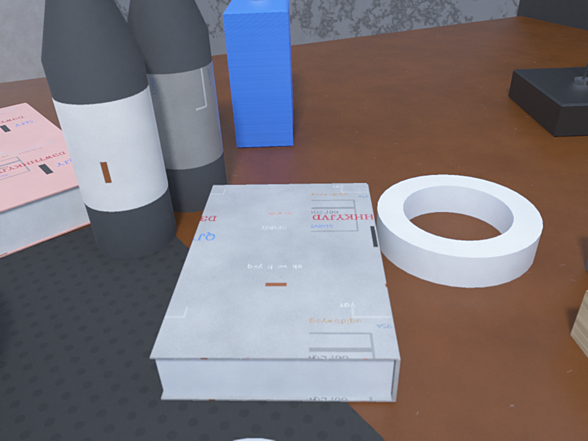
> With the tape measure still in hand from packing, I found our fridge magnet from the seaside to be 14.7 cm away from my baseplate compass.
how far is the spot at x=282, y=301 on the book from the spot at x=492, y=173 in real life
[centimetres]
27.6
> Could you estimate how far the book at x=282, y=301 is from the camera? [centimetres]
26.8
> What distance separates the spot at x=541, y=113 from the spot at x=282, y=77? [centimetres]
28.7
